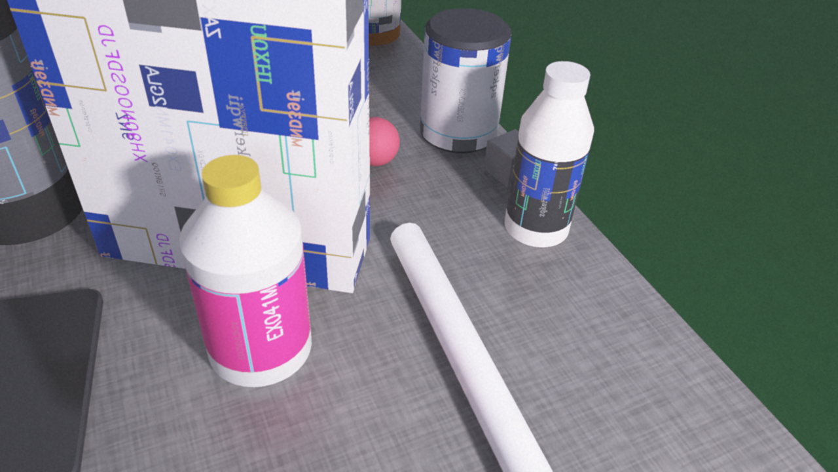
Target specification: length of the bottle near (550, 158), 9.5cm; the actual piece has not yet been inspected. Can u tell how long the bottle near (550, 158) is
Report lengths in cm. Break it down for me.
Distance from the camera ≈ 52.0 cm
Edges: (528, 245), (572, 62)
Size in pixels = sqrt((572 - 528)^2 + (245 - 62)^2) = 188 px
Focal length ≈ 700 px
Actual size = distance from the camera * size in pixels / focal length = 52.0 * 188 / 700 = 14.0 cm
